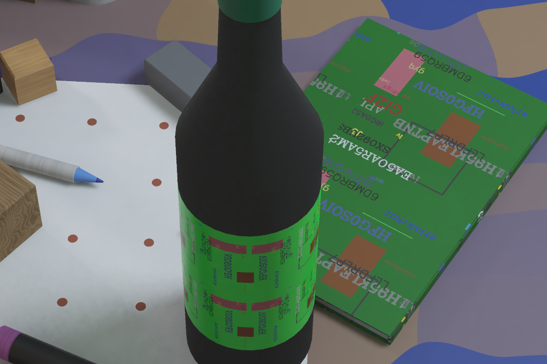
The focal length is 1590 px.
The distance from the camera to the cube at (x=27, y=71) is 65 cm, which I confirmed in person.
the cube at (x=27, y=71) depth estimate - 65 cm
